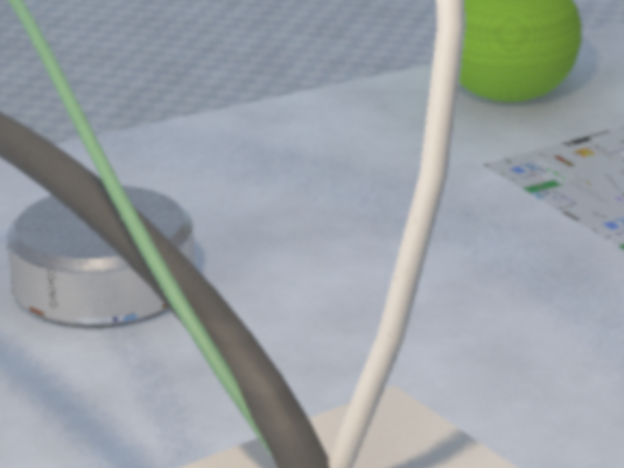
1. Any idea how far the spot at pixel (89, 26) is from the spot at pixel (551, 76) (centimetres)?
200.1cm
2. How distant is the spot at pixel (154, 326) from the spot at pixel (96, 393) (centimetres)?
6.1cm
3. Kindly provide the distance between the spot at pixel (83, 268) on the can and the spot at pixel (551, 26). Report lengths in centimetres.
32.8cm
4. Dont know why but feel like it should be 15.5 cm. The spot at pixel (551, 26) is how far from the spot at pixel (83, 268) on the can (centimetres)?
32.8cm
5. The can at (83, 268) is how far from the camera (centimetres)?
91.8cm
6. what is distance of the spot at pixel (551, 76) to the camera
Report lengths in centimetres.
112.9cm
